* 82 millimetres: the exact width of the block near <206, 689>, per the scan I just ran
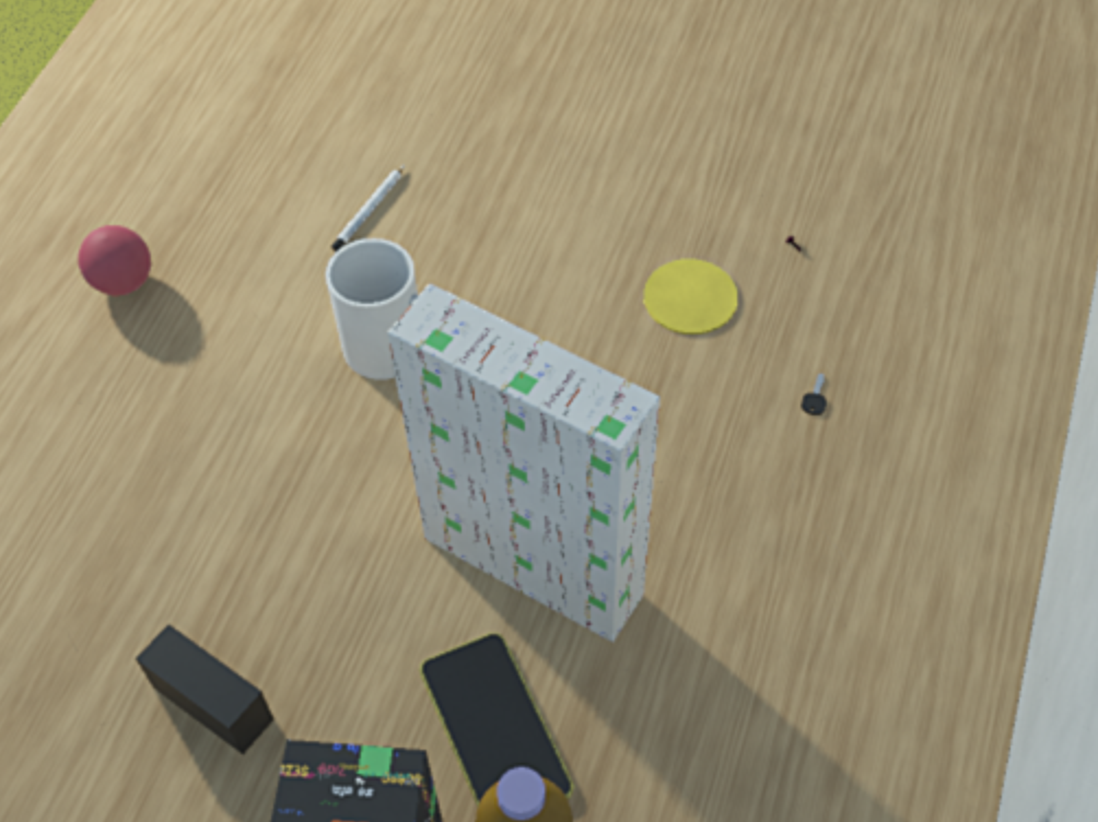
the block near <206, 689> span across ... 82 millimetres.
